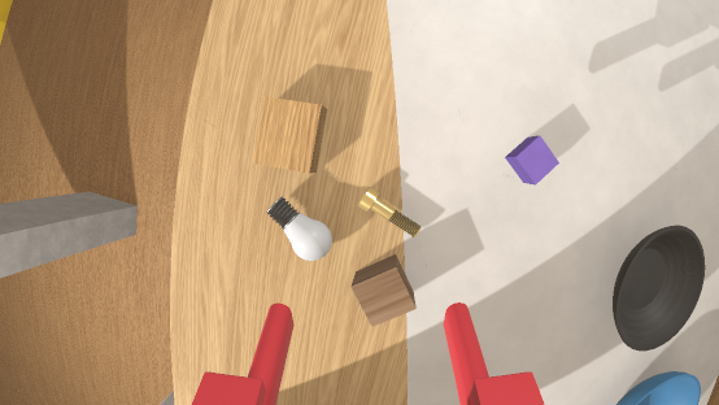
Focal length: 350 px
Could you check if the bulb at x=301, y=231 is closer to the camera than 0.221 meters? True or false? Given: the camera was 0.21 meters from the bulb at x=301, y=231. True
